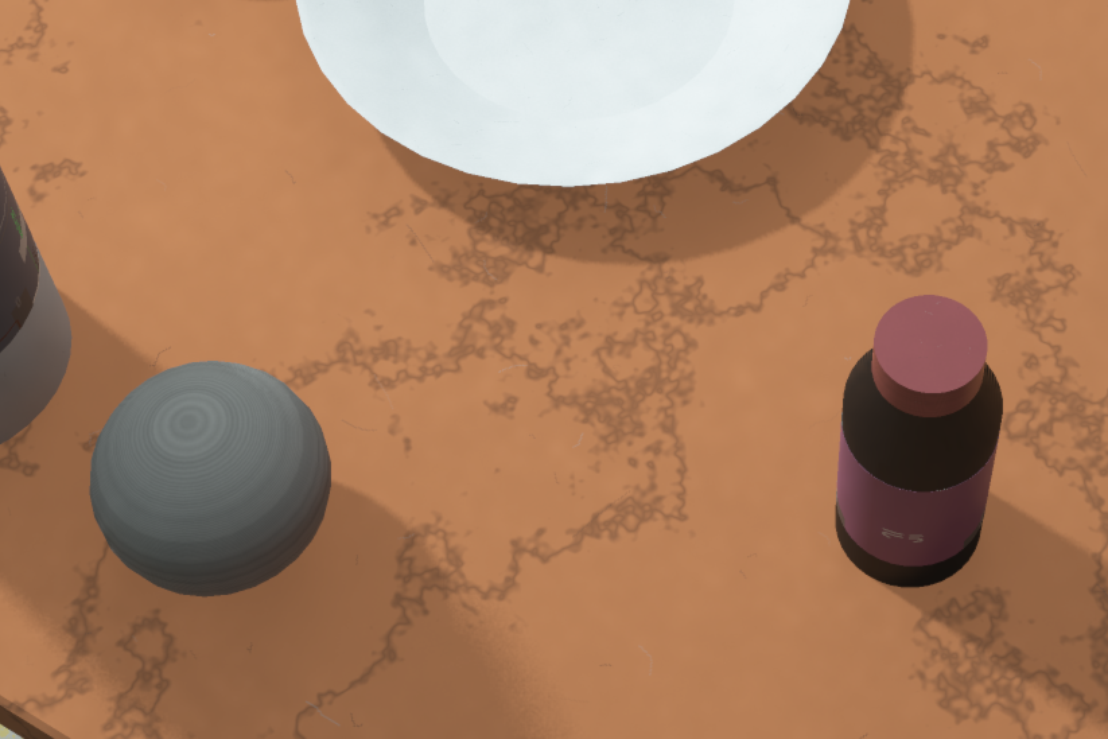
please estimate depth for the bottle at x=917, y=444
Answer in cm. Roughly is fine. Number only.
63
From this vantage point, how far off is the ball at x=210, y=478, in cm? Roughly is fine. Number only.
64
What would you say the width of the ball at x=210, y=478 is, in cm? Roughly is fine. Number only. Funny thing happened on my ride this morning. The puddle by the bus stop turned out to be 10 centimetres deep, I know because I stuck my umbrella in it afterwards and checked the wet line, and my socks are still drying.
6
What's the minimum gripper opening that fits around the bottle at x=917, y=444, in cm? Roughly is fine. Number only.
4
